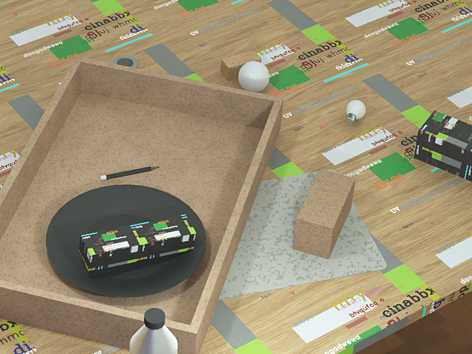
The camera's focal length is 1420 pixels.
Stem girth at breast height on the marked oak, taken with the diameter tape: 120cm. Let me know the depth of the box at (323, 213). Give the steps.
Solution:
Real span ≈ 15.0 cm
Edges: (306, 252), (340, 174)
Span in pixels = √((340 − 306)² + (252 − 174)²) = 85 px
Distance from the camera = focal length × real span ÷ span in pixels = 1420 × 15.0 ÷ 85 = 250.6 cm
